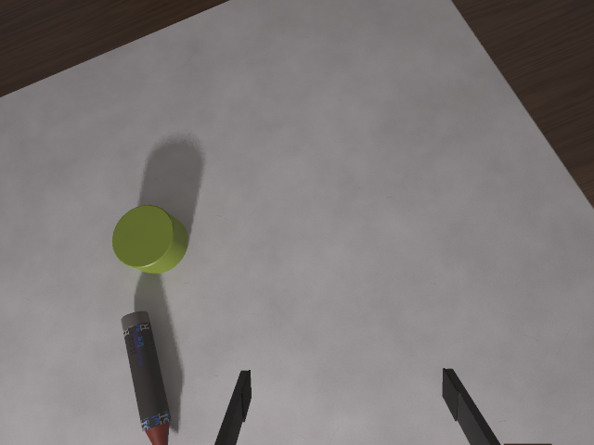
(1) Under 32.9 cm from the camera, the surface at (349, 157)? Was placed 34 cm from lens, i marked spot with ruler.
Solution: no
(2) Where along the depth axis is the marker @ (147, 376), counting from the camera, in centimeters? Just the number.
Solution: 29.4
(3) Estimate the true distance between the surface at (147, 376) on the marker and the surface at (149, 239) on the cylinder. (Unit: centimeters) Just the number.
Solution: 9.9
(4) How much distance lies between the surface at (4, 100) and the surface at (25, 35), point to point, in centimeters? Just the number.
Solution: 116.8
